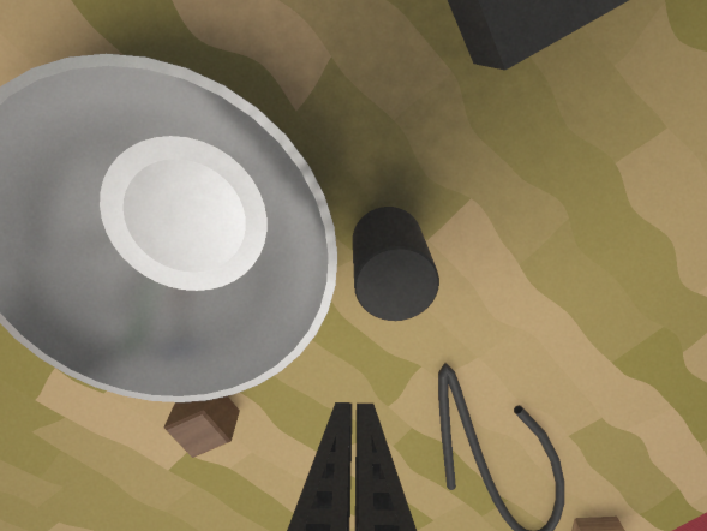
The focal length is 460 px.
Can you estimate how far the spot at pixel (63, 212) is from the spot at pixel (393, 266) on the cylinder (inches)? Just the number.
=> 5
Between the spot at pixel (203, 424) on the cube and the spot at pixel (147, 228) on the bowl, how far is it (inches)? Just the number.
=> 3.6
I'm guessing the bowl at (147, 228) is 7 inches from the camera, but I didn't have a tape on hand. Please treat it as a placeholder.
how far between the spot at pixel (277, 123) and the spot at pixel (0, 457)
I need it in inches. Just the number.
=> 9.2
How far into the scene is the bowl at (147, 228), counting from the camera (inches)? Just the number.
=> 7.3
